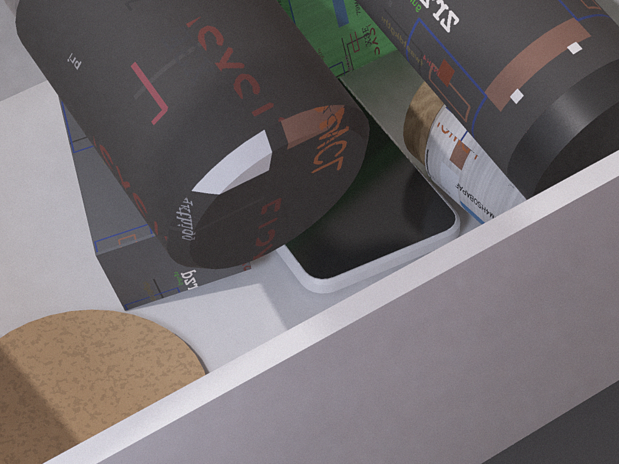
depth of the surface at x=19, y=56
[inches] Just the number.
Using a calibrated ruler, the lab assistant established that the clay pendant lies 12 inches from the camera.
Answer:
35
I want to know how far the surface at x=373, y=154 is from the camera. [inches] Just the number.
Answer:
33.8
